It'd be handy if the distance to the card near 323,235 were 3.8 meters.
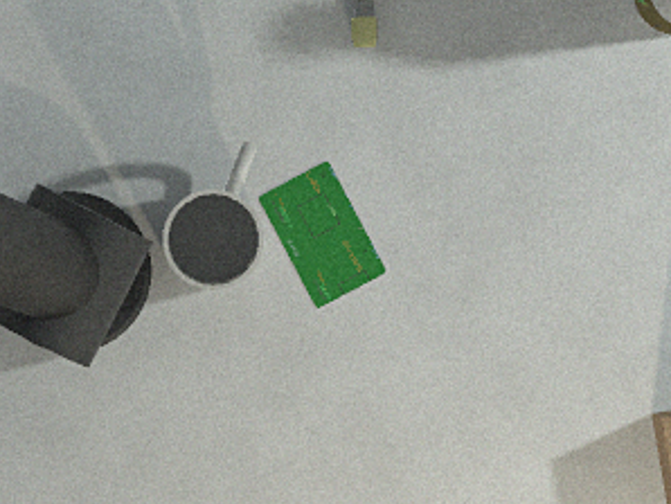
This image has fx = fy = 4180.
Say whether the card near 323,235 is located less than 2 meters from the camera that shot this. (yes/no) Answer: No.
